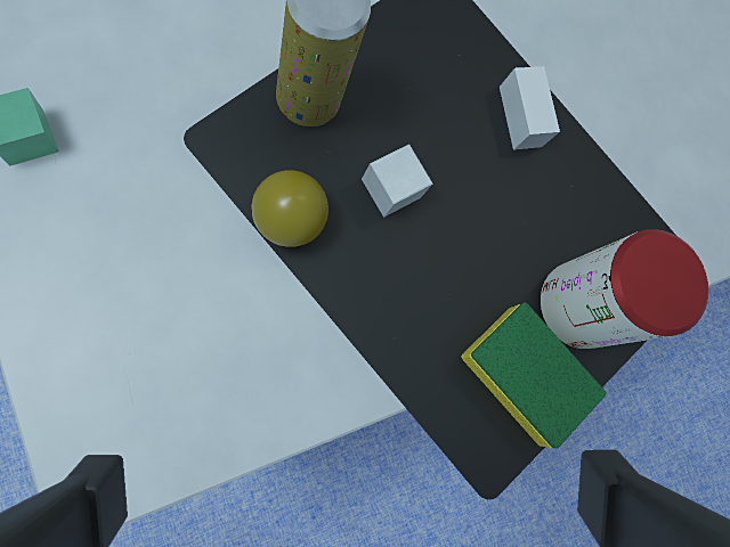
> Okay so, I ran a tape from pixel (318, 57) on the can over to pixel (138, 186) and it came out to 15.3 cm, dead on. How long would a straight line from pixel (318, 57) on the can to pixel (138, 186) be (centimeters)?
15.3 centimeters.
